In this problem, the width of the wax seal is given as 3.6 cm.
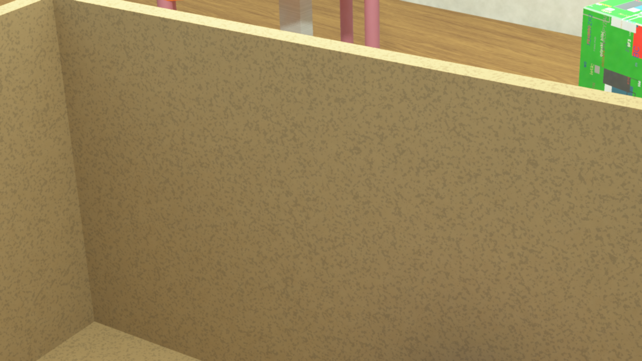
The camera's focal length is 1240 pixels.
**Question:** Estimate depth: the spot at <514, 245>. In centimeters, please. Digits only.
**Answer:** 59.2

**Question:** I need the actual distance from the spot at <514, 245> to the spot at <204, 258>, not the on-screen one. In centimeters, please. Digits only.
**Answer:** 20.3

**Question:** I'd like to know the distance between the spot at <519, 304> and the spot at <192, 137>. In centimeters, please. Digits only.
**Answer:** 20.4

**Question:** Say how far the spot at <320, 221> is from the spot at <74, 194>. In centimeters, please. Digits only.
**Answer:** 18.1

